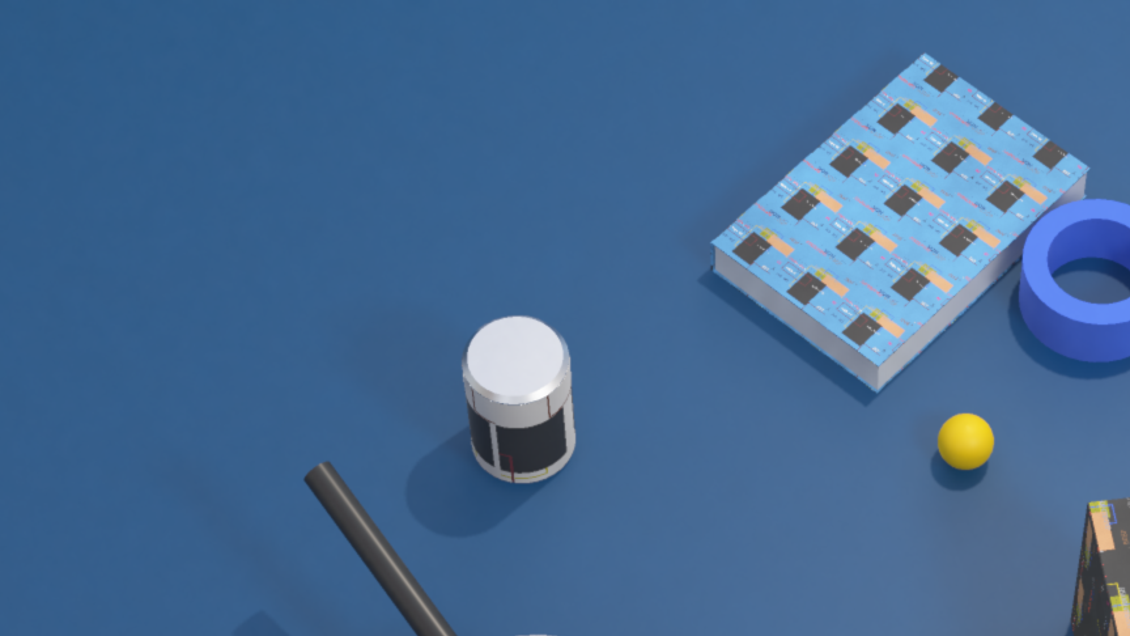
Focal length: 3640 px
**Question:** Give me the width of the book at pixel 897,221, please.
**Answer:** Approximately 0.17 meters.

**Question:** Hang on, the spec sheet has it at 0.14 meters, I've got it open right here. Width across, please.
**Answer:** 0.14 meters.

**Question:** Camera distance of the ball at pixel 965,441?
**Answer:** Approximately 2.12 meters.

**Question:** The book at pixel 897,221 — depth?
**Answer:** Approximately 2.2 meters.

